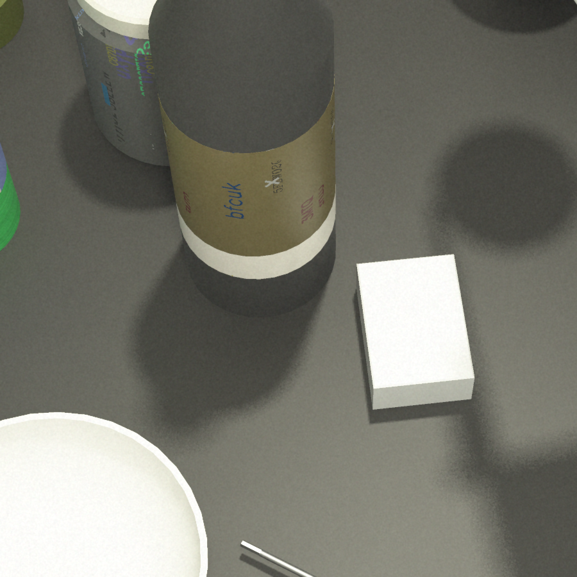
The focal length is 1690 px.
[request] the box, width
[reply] It measures about 49 mm.
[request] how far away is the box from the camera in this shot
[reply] Roughly 809 mm.
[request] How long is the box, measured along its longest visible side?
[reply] Around 71 mm long.
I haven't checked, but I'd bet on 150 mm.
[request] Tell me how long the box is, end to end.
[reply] Roughly 71 mm.
